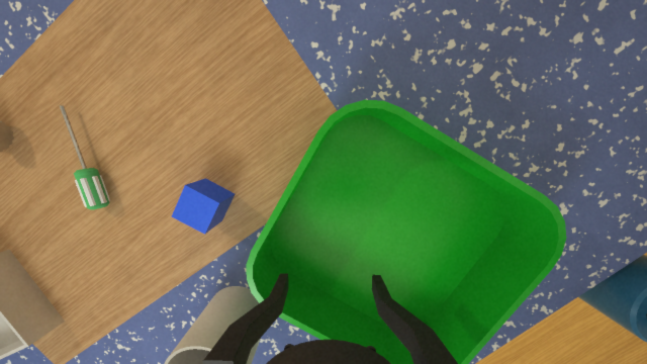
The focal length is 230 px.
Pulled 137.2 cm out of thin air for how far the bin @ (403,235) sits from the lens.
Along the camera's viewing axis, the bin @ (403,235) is 27 cm out.
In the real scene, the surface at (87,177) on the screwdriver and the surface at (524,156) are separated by 47.5 cm, point to point.
